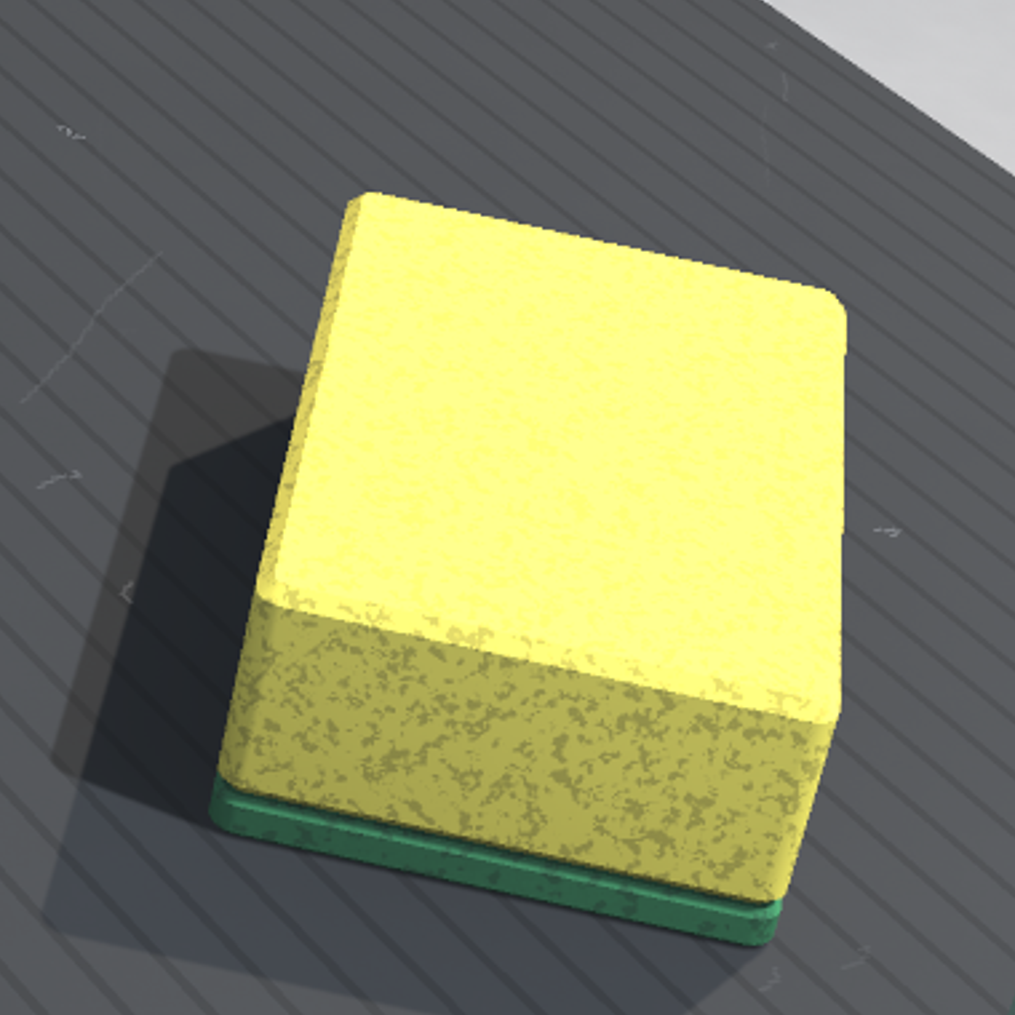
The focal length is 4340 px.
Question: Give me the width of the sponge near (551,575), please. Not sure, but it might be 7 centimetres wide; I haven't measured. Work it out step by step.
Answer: Depth ~ 54.5 cm
Edge pixels: (275, 507), (839, 629)
Apparent size = sqrt((839 - 275)**2 + (629 - 507)**2) = 577 px
True size = depth * apparent size / focal length = 54.5 * 577 / 4340 = 7.2 cm
